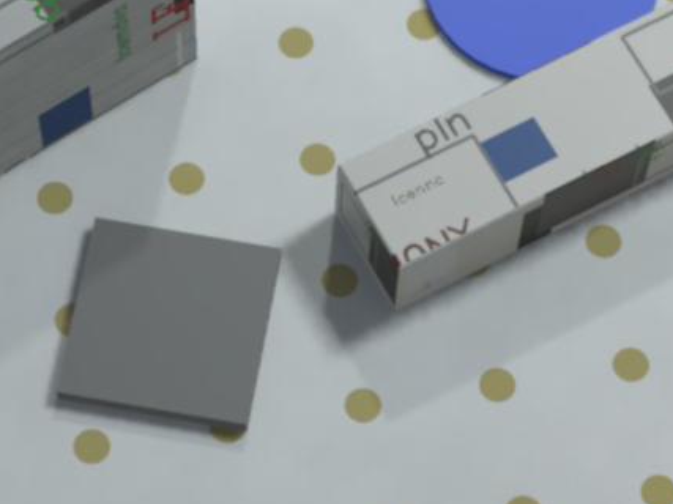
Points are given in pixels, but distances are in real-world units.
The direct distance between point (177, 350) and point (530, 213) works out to 0.13 m.
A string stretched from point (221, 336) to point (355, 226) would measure 0.06 m.
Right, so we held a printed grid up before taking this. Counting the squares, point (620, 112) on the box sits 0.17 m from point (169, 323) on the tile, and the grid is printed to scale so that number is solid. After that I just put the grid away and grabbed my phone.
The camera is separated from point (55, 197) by 1.05 m.
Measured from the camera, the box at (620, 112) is 1.02 m away.
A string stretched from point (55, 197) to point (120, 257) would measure 0.04 m.
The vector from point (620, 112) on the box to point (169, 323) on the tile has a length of 0.17 m.
